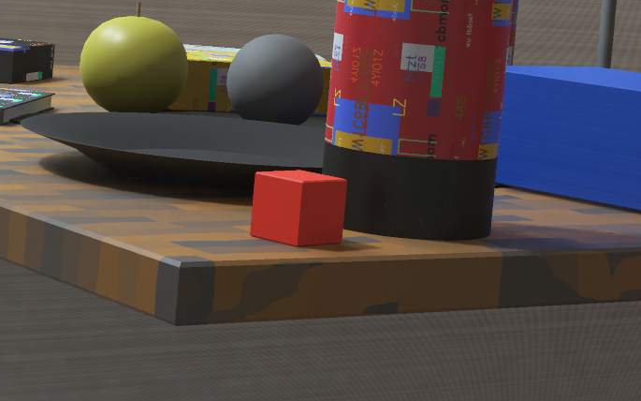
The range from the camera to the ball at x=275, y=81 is 142.9 centimeters.
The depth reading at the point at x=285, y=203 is 98.8 centimeters.
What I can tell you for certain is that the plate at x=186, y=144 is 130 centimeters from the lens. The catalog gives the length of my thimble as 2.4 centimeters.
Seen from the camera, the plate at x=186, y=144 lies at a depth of 130 centimeters.
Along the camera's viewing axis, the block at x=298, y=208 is 99.2 centimeters out.
